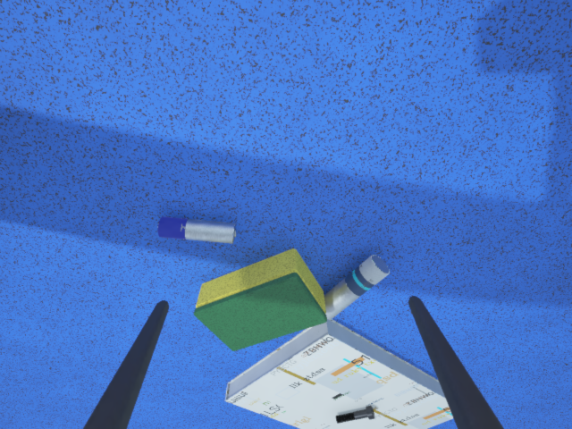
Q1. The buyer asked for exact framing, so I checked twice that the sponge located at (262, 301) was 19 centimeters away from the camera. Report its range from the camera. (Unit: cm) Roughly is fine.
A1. 19 centimeters.

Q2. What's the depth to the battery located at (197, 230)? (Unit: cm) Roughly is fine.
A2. 18 centimeters.

